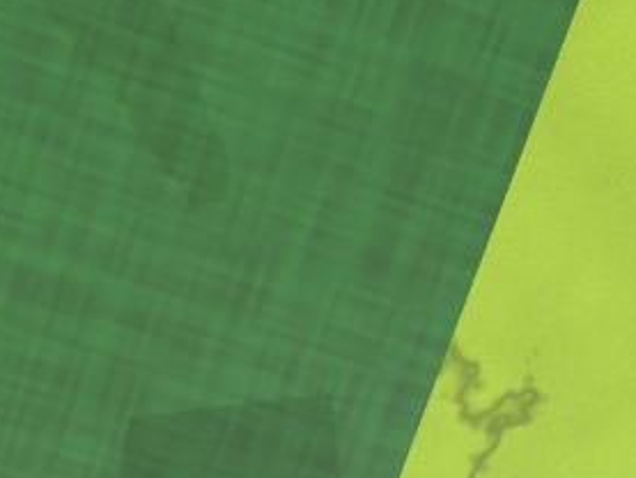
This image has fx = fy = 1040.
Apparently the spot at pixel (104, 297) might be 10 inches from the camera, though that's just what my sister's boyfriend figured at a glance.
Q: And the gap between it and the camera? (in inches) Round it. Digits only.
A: 7
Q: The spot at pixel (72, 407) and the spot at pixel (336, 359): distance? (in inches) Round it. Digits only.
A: 2
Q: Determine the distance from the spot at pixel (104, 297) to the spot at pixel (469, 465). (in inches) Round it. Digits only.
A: 3
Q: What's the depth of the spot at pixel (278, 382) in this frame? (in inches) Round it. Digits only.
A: 7
